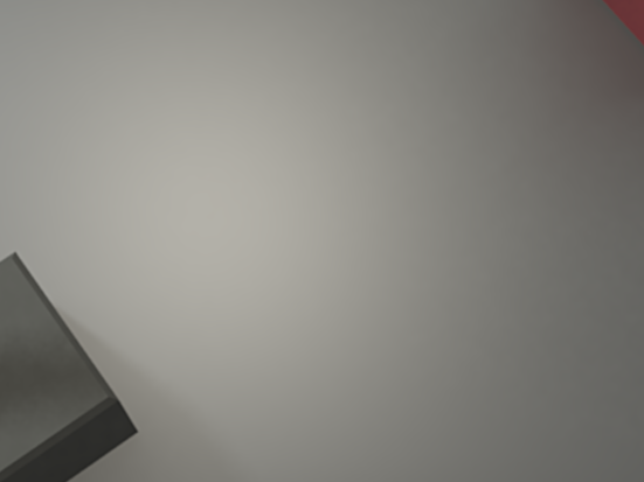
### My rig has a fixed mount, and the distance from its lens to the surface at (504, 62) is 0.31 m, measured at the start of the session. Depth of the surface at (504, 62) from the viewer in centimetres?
31 centimeters

